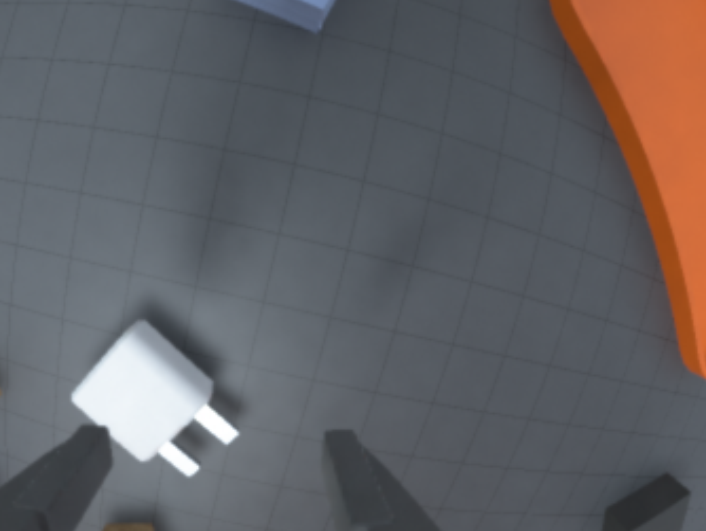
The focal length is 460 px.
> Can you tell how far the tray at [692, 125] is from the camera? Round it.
18 centimetres
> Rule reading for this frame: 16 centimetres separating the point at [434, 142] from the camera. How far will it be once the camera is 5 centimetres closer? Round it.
11 centimetres
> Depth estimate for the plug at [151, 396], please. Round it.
13 centimetres
